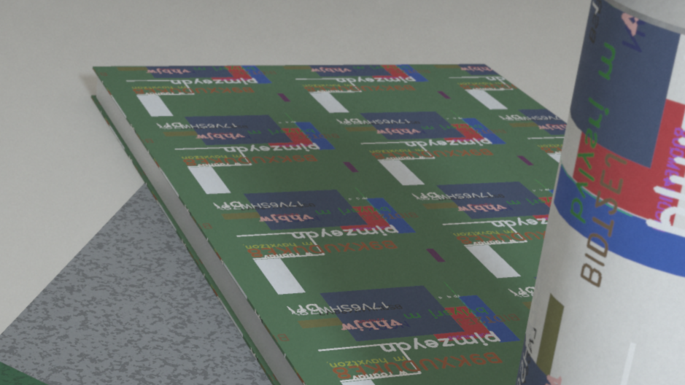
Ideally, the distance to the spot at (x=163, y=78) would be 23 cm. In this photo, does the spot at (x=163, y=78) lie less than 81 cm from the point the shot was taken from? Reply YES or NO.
YES
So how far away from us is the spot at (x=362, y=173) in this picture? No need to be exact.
46 cm
